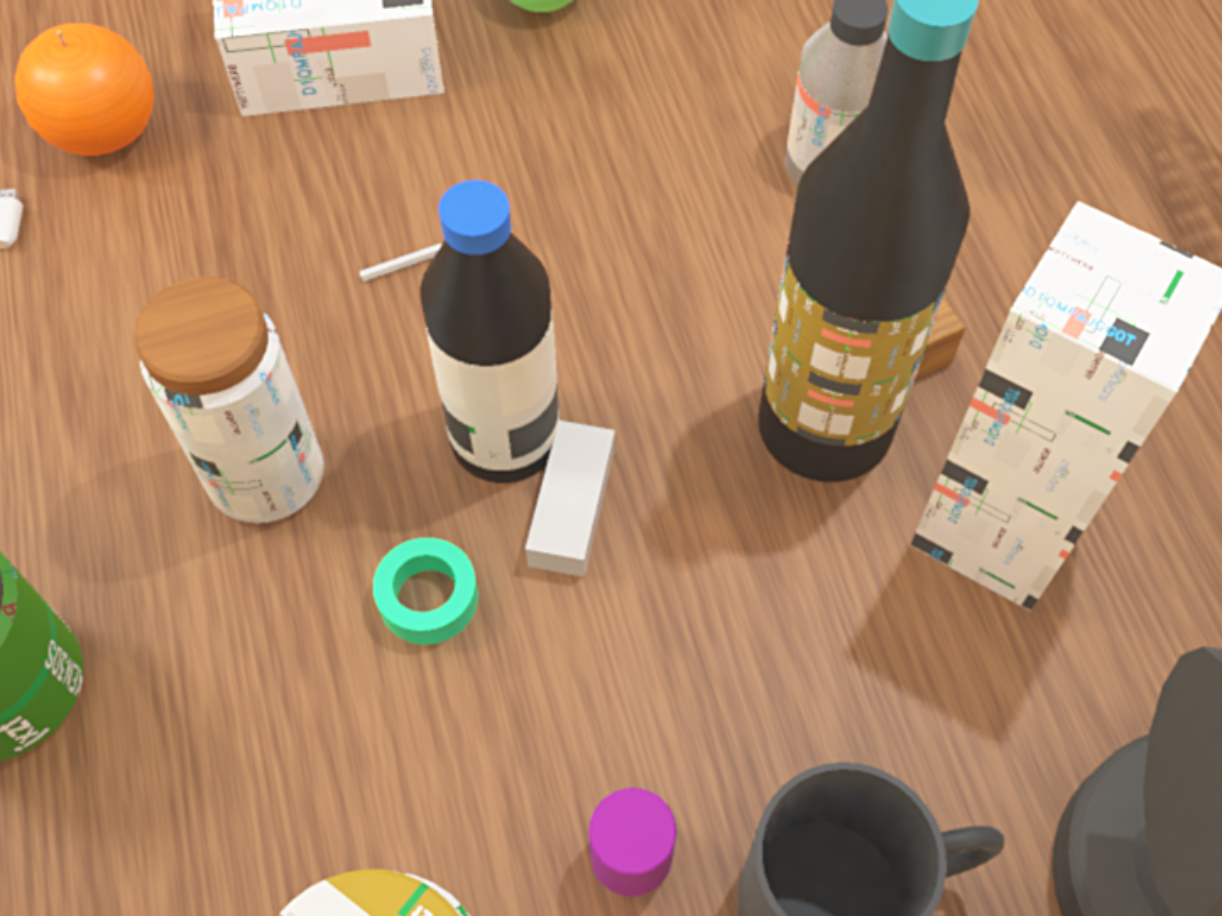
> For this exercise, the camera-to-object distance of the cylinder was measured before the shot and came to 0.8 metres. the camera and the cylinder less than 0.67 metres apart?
No
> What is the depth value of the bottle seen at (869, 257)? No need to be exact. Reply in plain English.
It's 0.76 metres away.
